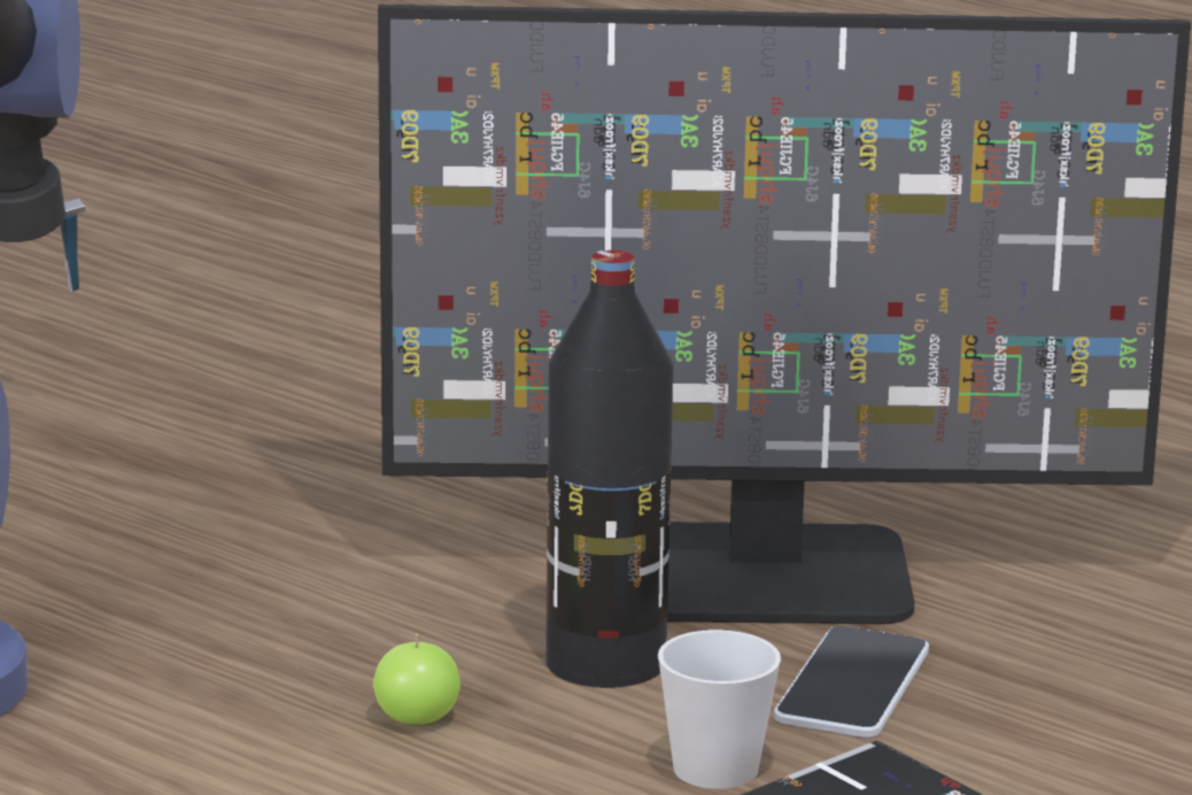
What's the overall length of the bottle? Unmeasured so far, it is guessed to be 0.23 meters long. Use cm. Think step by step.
Distance ≈ 232.2 cm
Edges: (603, 687), (614, 251)
Size in pixels = √((614 - 603)² + (687 - 251)²) = 436 px
Focal length ≈ 3300 px
True size = distance · size in pixels / focal length = 232.2 · 436 / 3300 = 30.7 cm
